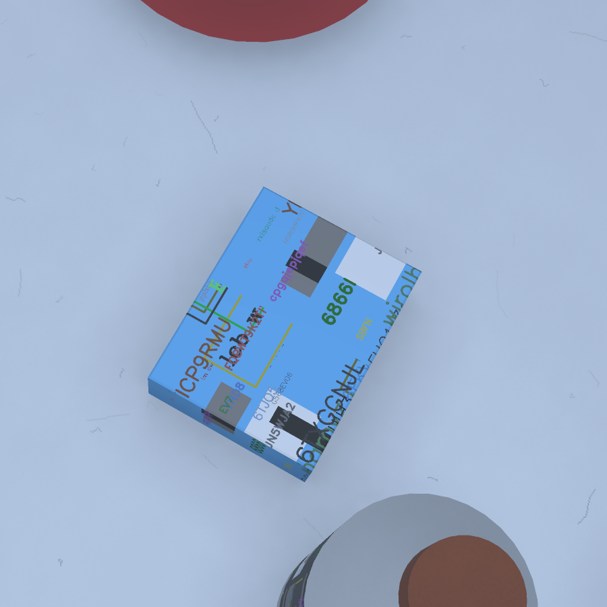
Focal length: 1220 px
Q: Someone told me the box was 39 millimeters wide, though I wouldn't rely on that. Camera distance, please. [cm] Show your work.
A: True span ≈ 7.2 cm
Opposite edges: (203, 285), (363, 377)
Apparent span = √((363 − 203)² + (377 − 285)²) = 185 px
Depth = focal length × true span / apparent span = 1220 × 7.2 / 185 = 47.5 cm
